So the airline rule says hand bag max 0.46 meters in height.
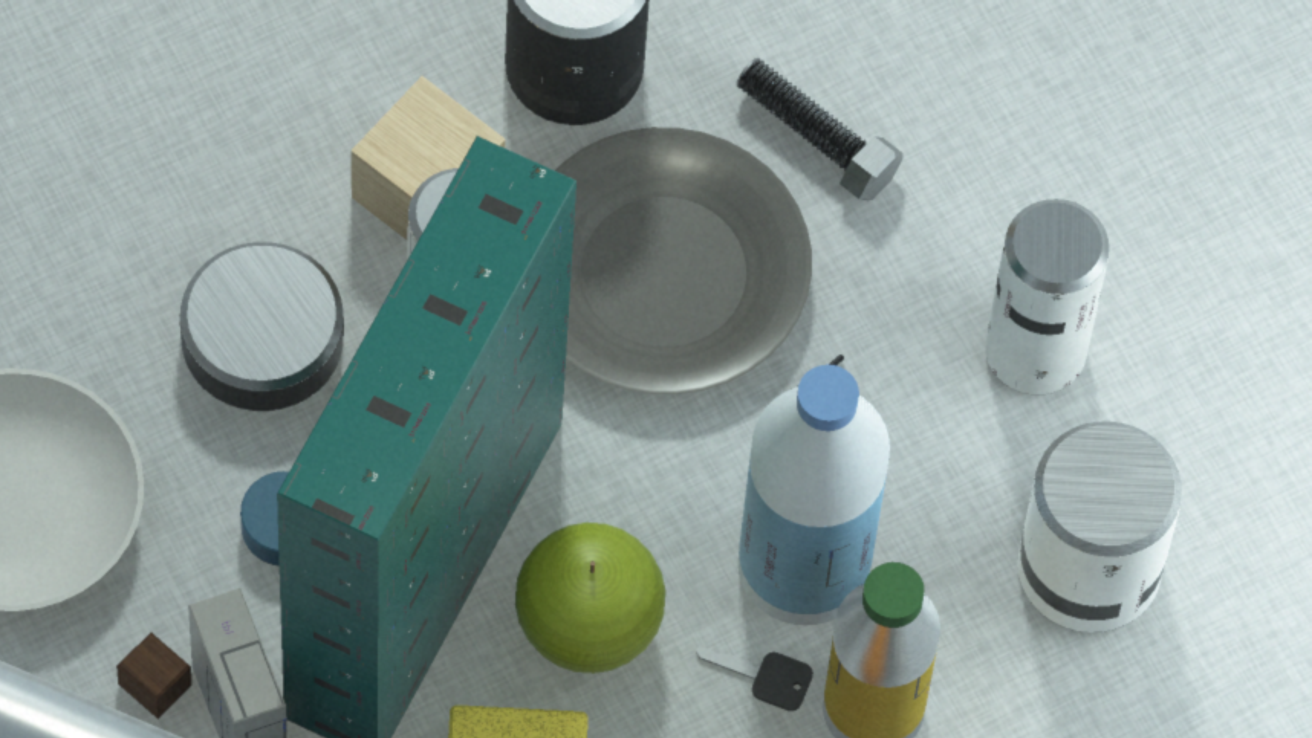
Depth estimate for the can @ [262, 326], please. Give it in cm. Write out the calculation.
Actual size ≈ 8.4 cm
Opposite edges: (181, 326), (343, 326)
Size in the image = 343 - 181 = 162 px
Focal length ≈ 7260 px
Distance = focal length · actual size / size in the image = 7260 · 8.4 / 162 = 376.4 cm
